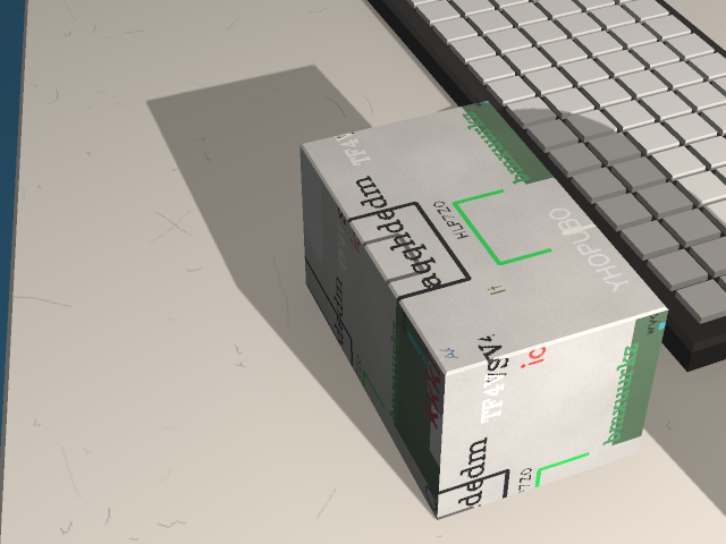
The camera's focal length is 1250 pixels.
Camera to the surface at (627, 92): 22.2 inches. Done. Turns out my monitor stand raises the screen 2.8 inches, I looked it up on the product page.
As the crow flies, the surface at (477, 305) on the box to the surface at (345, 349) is 3.5 inches.
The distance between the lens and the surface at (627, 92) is 22.2 inches.
